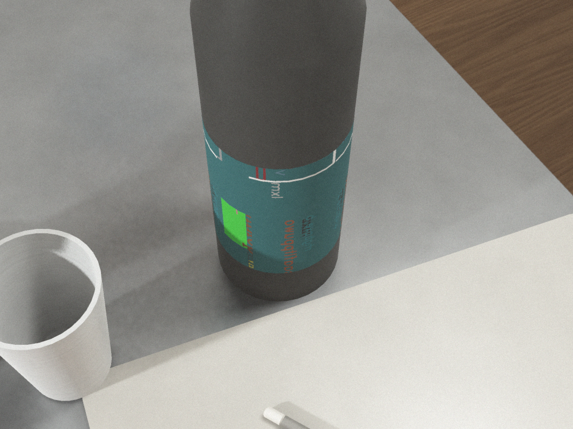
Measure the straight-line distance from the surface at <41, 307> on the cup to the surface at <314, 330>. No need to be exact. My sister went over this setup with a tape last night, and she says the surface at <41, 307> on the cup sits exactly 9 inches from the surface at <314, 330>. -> 9 inches
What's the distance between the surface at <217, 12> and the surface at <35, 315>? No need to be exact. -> 13 inches
